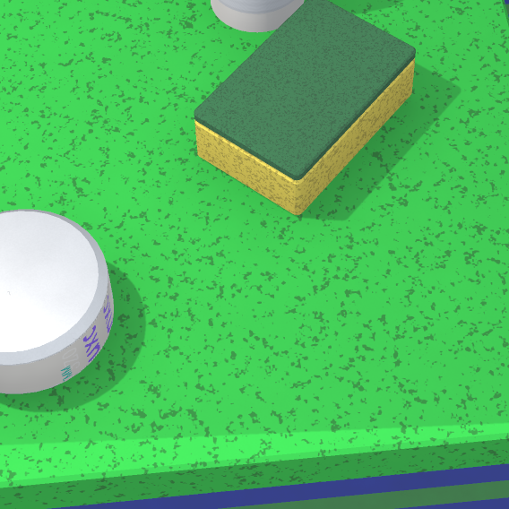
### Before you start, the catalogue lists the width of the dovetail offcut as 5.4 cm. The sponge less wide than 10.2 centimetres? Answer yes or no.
yes

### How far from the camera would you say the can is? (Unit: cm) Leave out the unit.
67.8

